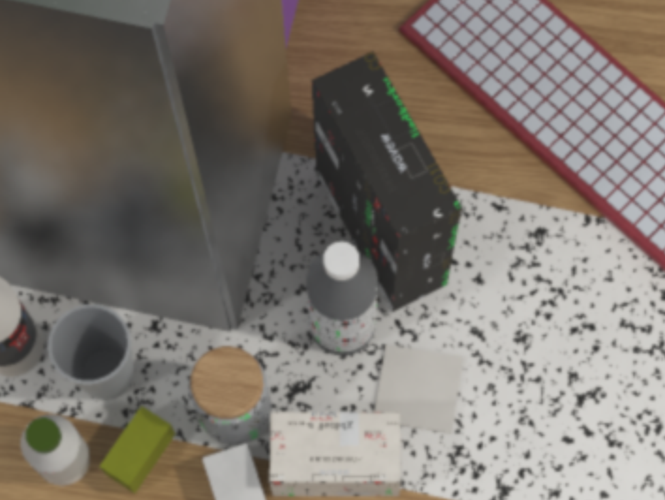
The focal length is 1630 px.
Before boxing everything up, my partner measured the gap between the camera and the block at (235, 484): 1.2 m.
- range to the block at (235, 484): 1.2 m
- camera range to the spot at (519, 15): 1.3 m
